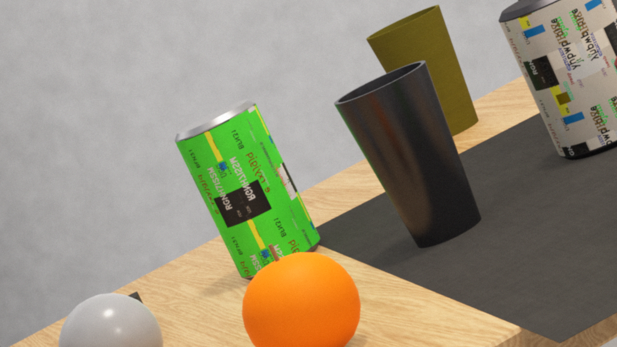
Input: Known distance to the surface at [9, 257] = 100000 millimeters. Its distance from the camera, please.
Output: I think there's been a mix-up: it looks like 3834 millimeters, not 100000 millimeters.
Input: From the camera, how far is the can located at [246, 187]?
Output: 1240 millimeters
